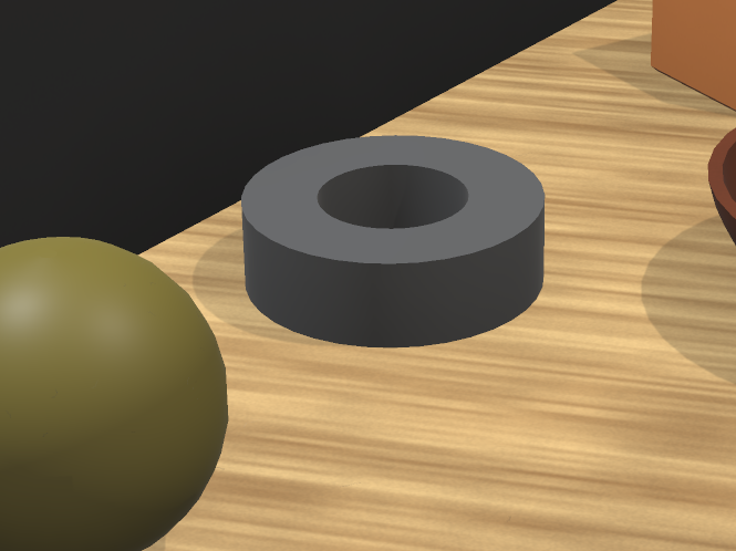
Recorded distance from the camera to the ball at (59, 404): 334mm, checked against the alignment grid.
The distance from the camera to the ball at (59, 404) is 334mm.
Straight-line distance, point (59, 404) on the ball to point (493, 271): 114mm.
